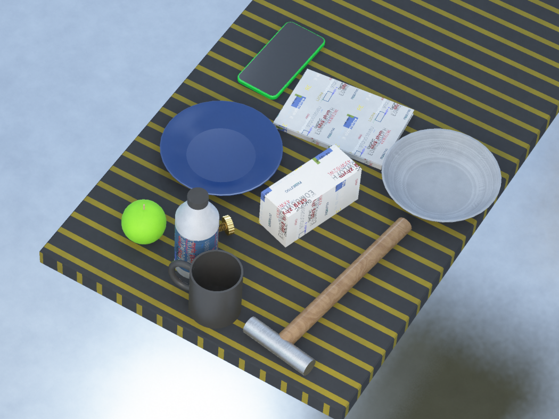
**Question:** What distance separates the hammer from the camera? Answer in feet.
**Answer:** ~10.4 feet

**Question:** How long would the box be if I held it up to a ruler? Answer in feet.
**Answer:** ~0.5 feet

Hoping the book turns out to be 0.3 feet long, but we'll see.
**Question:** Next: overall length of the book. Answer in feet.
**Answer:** ~0.6 feet

